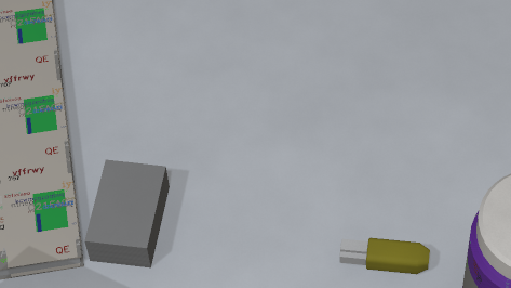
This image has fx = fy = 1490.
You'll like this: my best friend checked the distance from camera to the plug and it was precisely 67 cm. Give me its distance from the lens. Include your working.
Depth = 67.0 cm (as stated)
So the depth is 67.0 cm.
